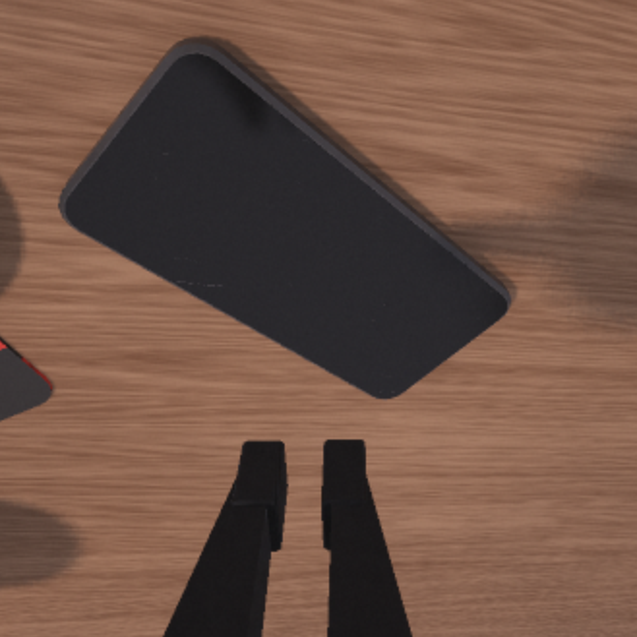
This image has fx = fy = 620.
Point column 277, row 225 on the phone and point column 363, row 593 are 0.124 m apart.
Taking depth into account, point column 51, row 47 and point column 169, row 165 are 0.041 m apart.
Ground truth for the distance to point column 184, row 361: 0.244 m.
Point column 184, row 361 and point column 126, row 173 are 0.086 m apart.
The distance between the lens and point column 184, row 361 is 0.244 m.
